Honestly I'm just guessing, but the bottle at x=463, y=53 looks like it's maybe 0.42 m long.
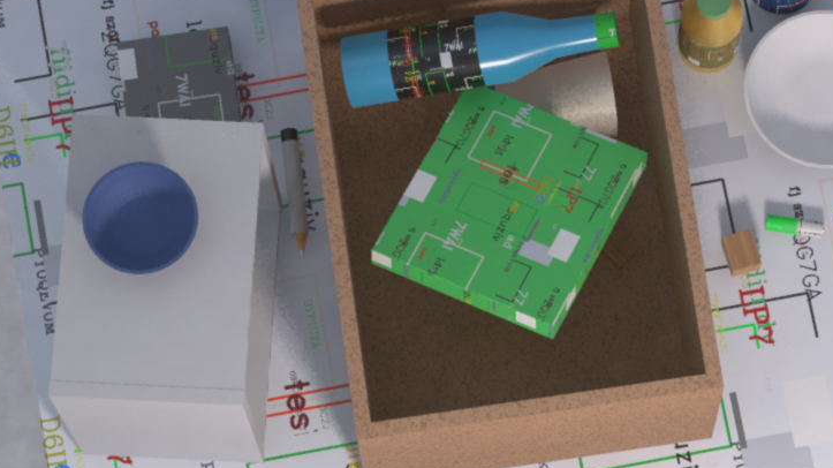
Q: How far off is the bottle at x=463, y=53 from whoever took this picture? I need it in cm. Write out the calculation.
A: Actual span: about 23.2 cm
Endpoints: (344, 73), (617, 28)
Span in pixels = sqrt((617 - 344)^2 + (73 - 28)^2) = 277 px
Focal length: about 3900 px
Distance = focal length * actual span / span in pixels = 3900 * 23.2 / 277 = 326.6 cm
